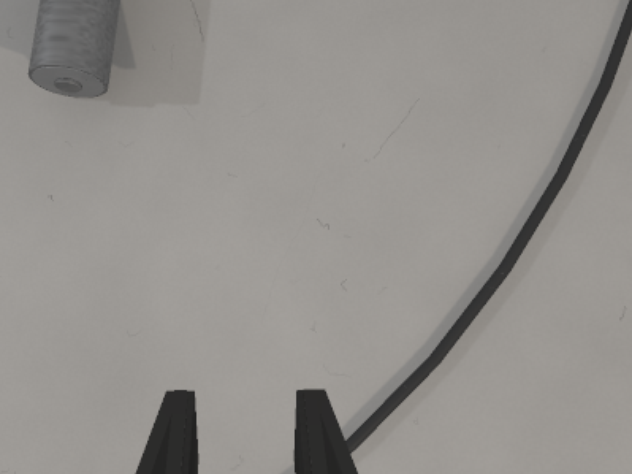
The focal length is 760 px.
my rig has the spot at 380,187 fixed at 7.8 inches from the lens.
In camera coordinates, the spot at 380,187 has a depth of 7.8 inches.
